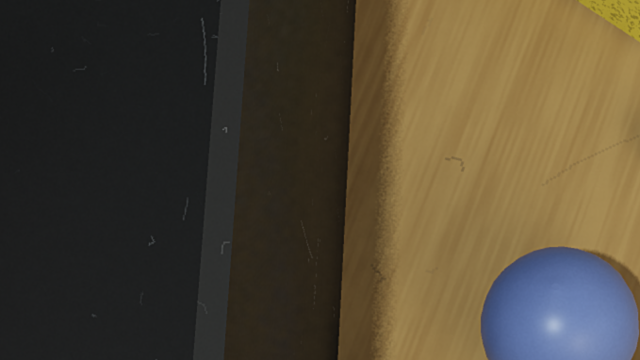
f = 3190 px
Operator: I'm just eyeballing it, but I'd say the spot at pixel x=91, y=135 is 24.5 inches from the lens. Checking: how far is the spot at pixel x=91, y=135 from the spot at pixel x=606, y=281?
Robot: A straight line from the spot at pixel x=91, y=135 to the spot at pixel x=606, y=281 would be 6.3 inches long.
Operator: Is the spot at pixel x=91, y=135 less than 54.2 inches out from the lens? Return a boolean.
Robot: True
